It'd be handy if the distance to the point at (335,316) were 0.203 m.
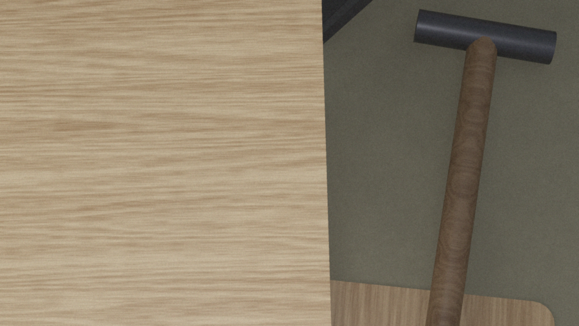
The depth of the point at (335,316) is 0.752 m.
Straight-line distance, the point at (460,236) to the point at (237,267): 0.35 m.
